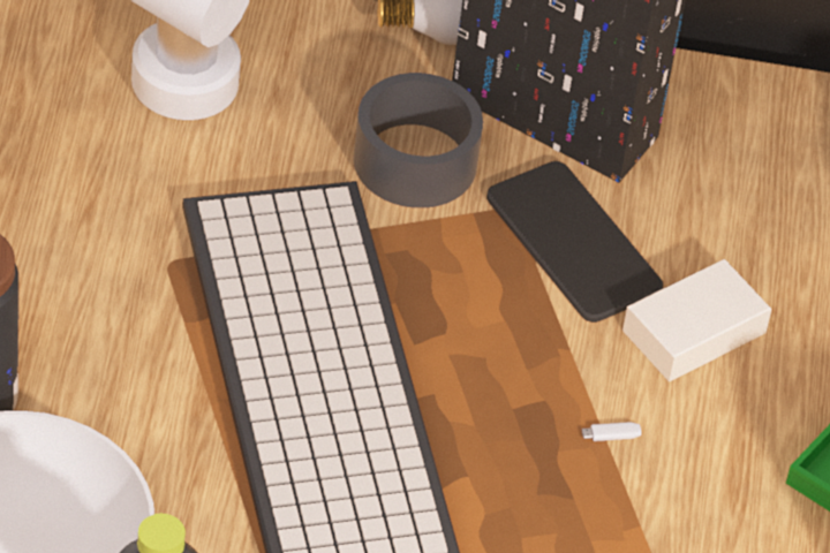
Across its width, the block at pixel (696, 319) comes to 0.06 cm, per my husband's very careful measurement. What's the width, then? 0.06 cm can't be right. It looks like about 0.06 meters.
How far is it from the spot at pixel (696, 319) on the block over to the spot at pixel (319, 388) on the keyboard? 0.28 meters.
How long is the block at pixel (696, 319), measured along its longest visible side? 0.1 meters.
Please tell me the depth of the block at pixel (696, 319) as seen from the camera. 2.84 meters.
